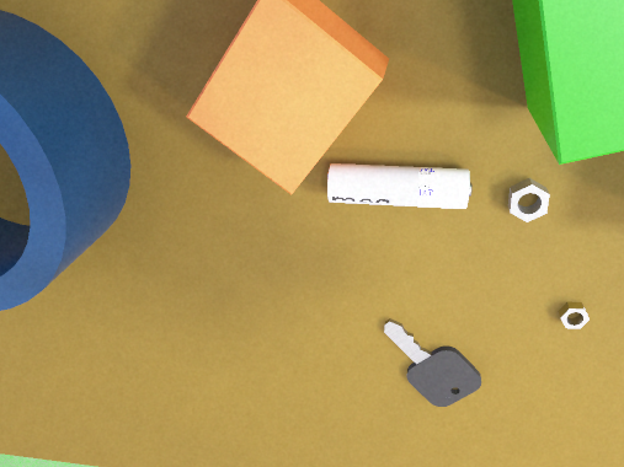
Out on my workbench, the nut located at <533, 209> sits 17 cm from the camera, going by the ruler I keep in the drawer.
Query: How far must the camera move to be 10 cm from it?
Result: 7 cm
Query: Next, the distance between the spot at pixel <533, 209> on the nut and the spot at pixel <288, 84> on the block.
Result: 8.2 cm
